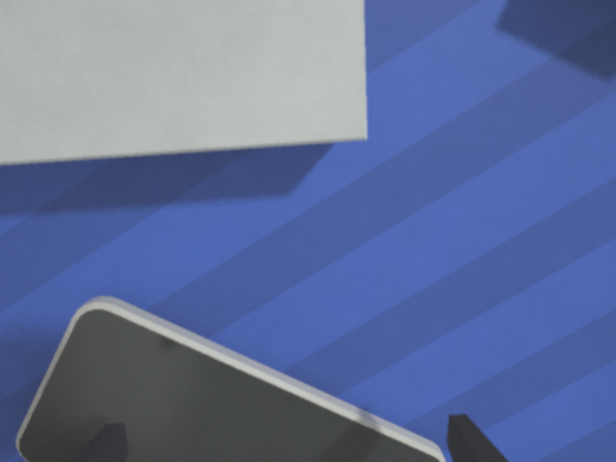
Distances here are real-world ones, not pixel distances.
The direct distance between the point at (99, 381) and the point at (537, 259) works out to 169 millimeters.
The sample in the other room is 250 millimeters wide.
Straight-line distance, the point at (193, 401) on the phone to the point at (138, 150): 101 millimeters.
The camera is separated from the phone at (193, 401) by 172 millimeters.
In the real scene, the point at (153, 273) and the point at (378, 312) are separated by 85 millimeters, point to point.
